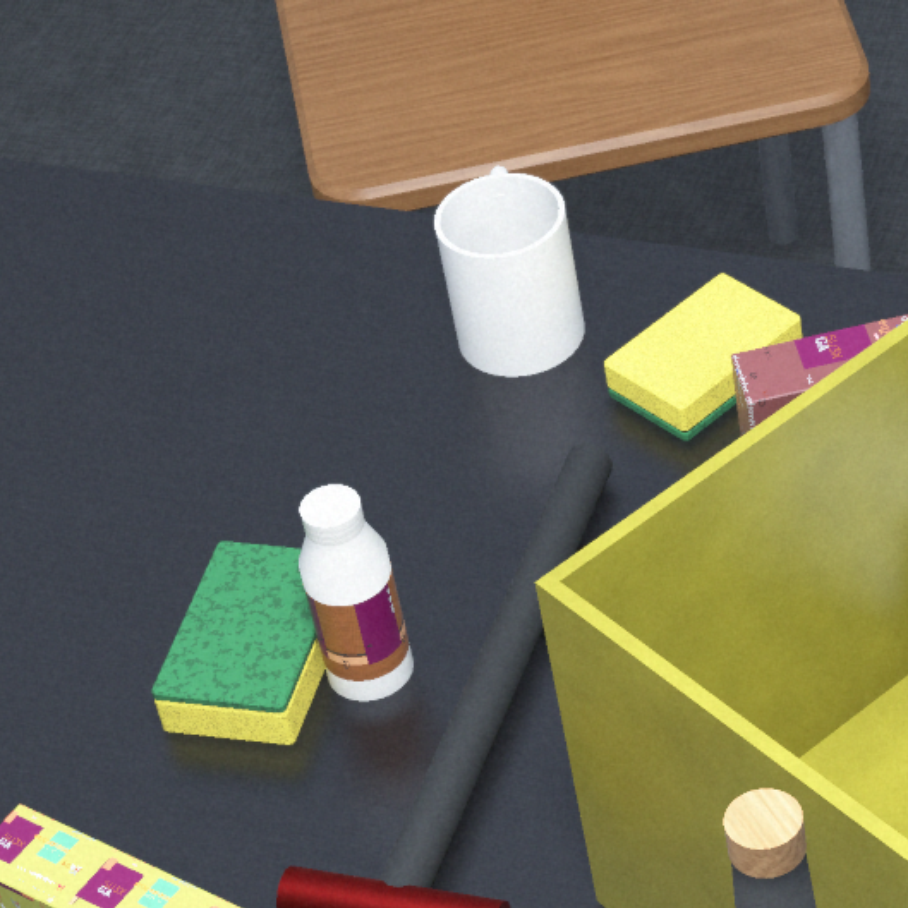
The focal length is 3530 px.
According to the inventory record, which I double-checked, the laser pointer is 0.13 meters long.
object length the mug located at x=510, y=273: 0.11 meters
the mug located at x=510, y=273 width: 0.07 meters
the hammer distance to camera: 1.74 meters
